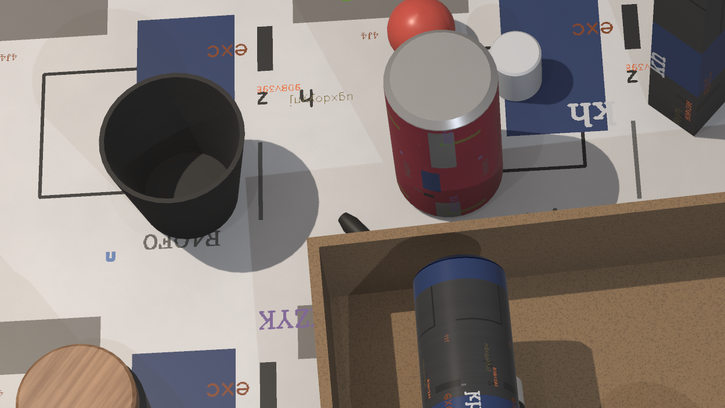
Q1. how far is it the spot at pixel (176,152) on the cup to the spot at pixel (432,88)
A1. 0.7 feet

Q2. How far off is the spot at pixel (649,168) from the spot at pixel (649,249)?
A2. 0.2 feet

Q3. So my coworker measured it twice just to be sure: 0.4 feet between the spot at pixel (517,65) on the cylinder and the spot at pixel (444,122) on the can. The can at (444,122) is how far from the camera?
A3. 4.4 feet

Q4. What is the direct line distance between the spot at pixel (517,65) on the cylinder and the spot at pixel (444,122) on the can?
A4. 0.4 feet

